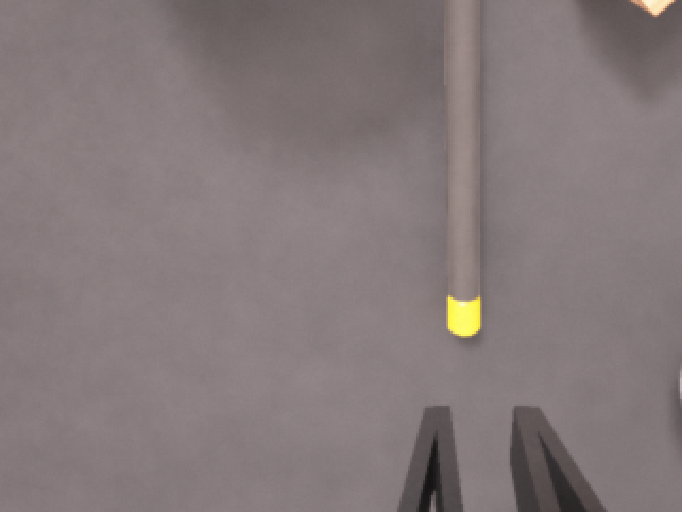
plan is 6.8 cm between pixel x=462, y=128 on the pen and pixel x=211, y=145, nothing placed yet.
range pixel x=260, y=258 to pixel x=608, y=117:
9.3 cm
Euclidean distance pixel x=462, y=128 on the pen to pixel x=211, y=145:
6 cm
